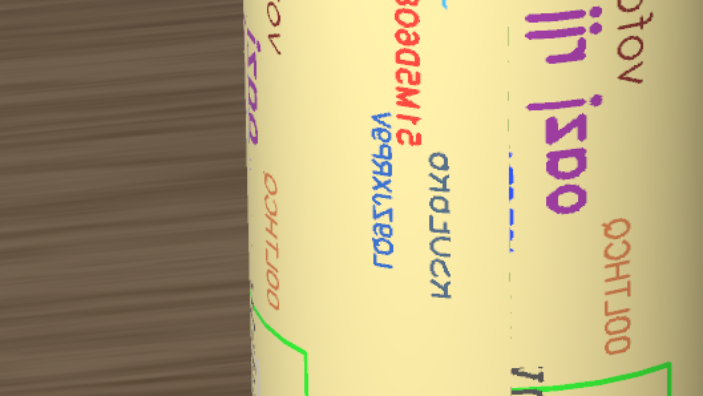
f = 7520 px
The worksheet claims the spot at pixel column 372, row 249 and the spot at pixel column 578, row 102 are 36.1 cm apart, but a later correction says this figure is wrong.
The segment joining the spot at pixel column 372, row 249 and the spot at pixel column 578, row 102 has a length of 2.7 cm.
